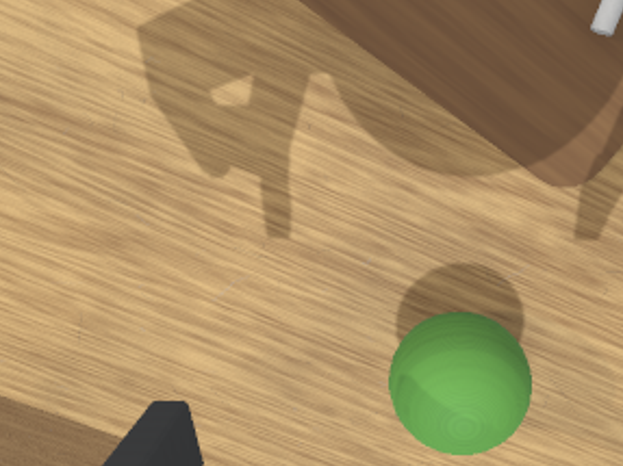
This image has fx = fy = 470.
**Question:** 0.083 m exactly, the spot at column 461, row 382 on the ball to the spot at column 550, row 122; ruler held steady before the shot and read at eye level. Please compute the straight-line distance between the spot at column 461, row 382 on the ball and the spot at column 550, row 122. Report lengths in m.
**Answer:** 0.083 m

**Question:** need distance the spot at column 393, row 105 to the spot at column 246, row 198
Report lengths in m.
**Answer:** about 0.058 m

